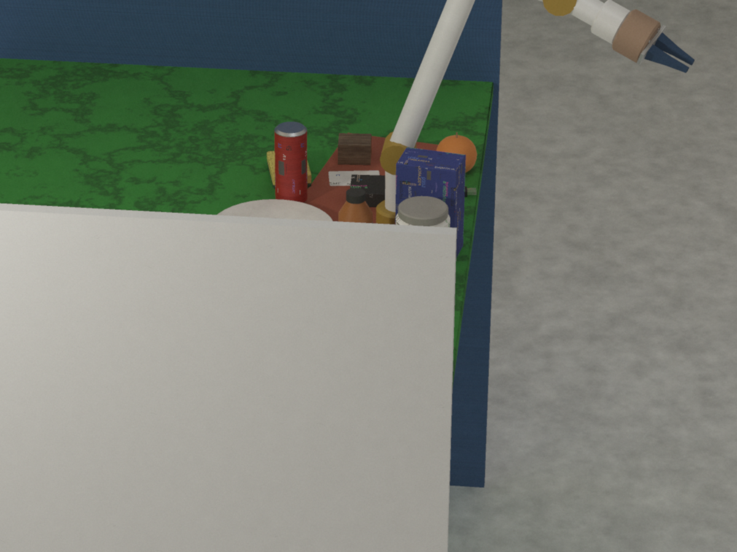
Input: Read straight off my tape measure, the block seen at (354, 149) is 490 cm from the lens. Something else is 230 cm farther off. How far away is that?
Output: 720 cm.
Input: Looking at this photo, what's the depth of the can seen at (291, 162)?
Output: Approximately 469 cm.
